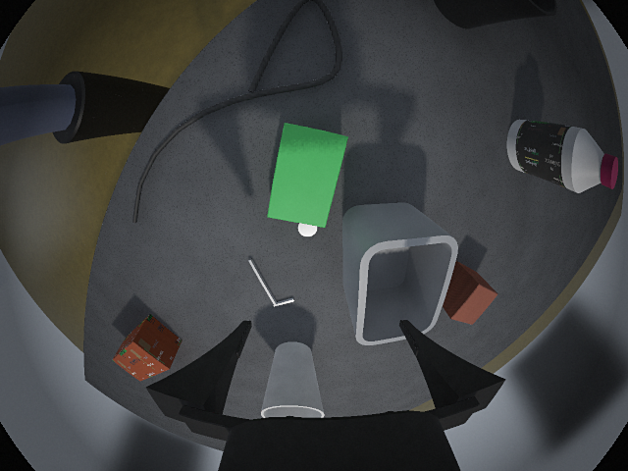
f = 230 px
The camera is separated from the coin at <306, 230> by 21.6 cm.
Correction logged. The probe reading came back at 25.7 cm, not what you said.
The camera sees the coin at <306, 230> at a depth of 25.7 cm.
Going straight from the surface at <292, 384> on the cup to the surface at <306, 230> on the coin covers 20.9 cm.
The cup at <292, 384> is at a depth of 26.2 cm.
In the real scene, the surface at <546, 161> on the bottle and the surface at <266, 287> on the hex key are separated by 39.3 cm, point to point.
